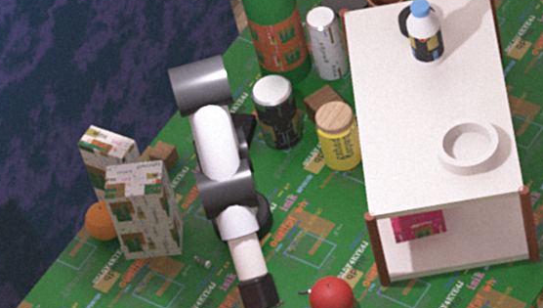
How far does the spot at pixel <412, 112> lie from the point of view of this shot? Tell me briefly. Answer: I'd say 3.94 m.
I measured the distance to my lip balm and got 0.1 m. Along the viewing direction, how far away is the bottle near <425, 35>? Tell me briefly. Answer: 3.93 m or so.
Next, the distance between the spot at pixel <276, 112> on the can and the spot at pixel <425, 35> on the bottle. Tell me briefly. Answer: 0.3 m
